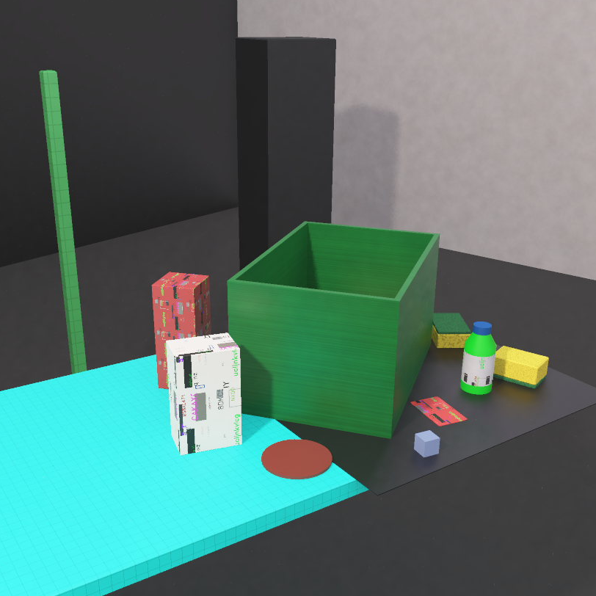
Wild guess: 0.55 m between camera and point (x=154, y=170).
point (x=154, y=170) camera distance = 5.12 m
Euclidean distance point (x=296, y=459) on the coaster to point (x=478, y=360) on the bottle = 0.37 m
